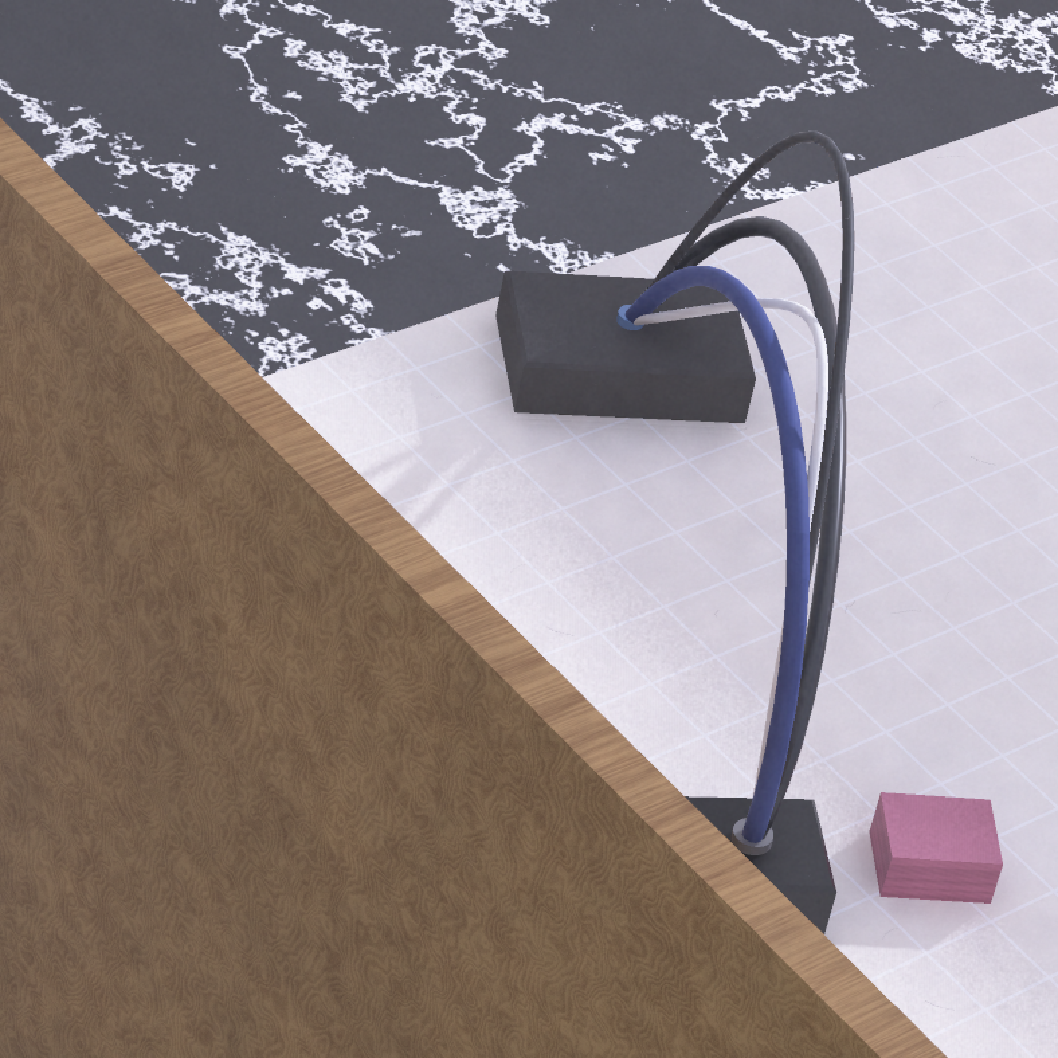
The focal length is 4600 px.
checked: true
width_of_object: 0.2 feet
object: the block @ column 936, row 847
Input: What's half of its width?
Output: 0.1 feet.
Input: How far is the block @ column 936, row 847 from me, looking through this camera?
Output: 7.2 feet.
